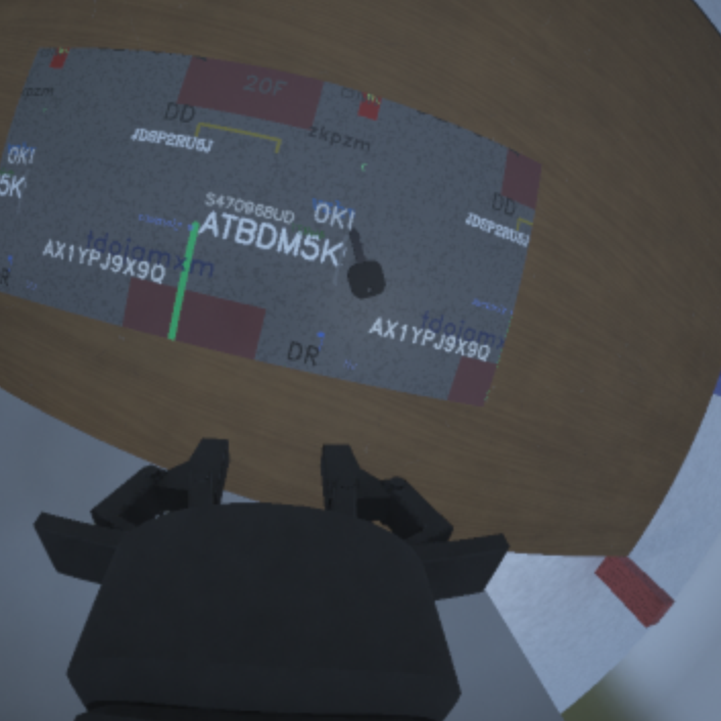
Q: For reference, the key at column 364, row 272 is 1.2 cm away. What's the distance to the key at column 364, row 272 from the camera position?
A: That 1.2 cm doesn't fit this picture. I'd estimate 29.4 cm.
